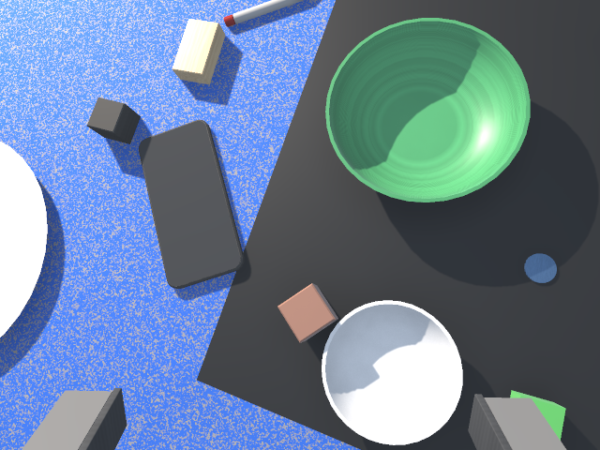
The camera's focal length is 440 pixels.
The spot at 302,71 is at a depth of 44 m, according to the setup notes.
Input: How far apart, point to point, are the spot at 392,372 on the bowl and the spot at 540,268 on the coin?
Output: 15 centimetres
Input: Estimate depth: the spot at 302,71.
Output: Roughly 44 centimetres. The 44 m figure must have the wrong number or unit.
